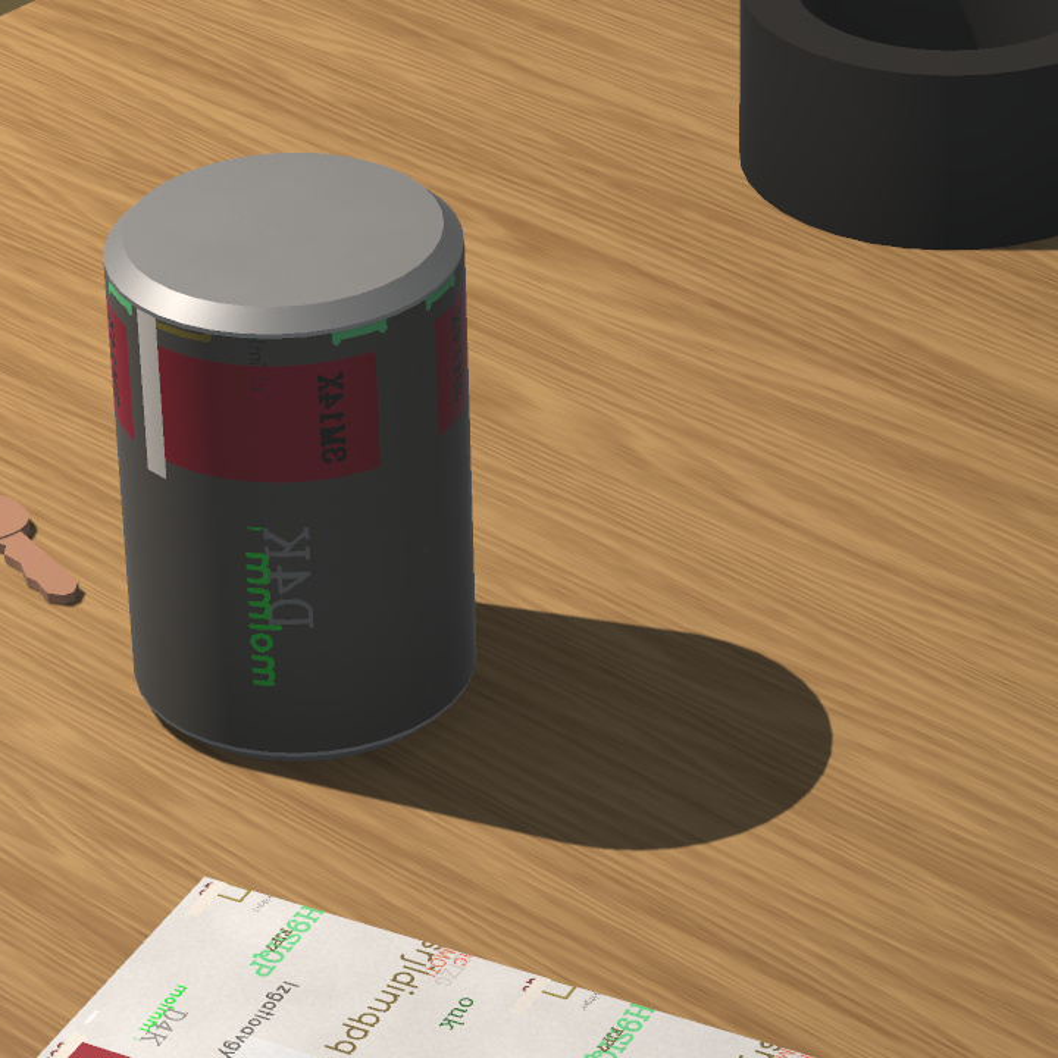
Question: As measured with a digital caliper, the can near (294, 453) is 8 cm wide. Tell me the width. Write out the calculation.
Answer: Real span = 8.0 cm (given)
There's nothing to calculate: the width is 8.0 cm.
